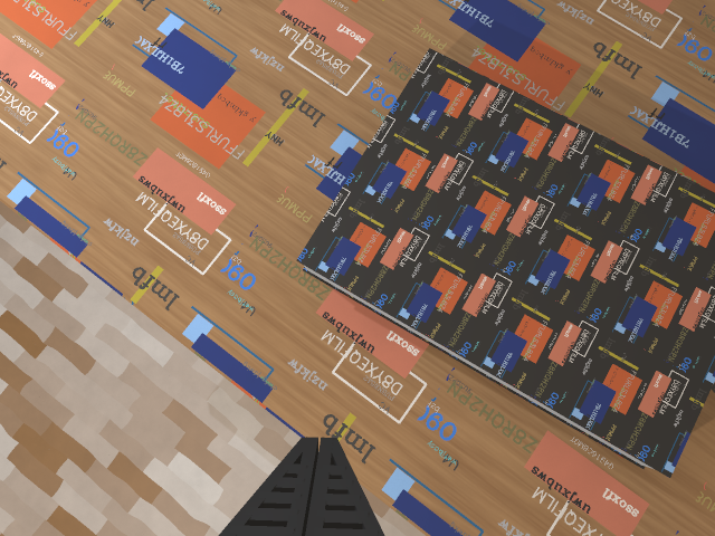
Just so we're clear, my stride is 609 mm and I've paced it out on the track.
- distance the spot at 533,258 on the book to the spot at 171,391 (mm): 911
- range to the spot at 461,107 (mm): 332
